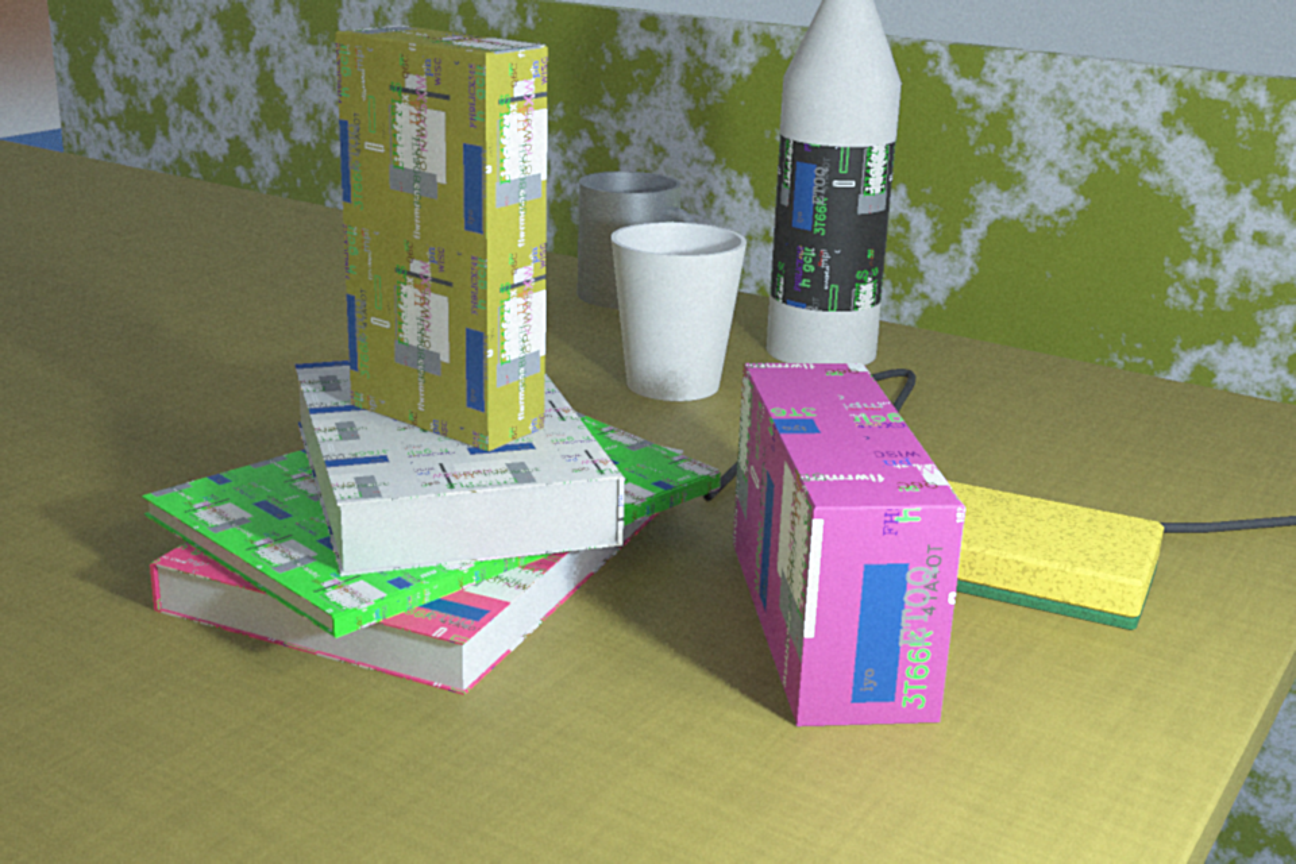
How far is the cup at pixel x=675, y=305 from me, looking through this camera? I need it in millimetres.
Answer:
927
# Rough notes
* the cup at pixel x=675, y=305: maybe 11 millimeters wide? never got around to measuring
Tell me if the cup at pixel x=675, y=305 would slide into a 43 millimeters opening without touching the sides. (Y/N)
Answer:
N
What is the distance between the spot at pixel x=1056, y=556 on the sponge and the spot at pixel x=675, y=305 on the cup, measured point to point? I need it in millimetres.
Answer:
310
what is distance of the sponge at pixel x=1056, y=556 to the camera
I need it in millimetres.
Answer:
708
